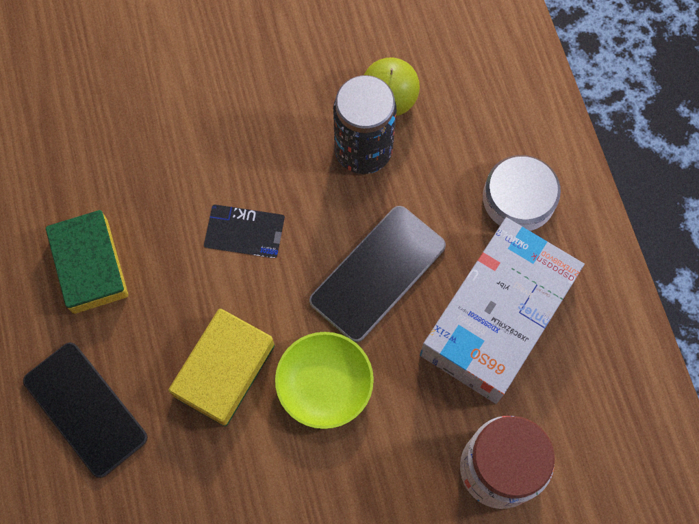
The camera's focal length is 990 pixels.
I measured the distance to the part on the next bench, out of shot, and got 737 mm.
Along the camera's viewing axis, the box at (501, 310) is 1053 mm out.
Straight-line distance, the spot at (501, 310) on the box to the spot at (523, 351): 49 mm.
